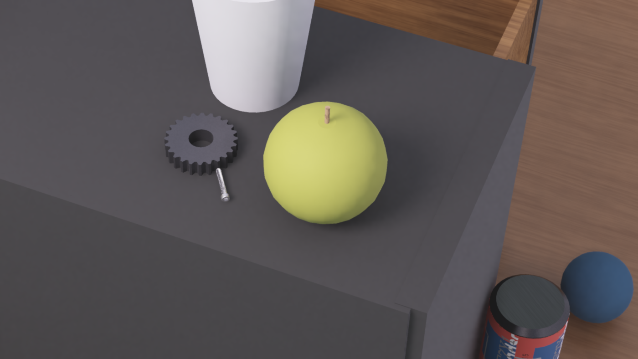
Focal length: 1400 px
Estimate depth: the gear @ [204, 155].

0.749 meters

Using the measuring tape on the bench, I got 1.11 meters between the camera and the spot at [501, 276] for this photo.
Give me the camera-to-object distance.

1.11 meters

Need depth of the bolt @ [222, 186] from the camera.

0.741 meters

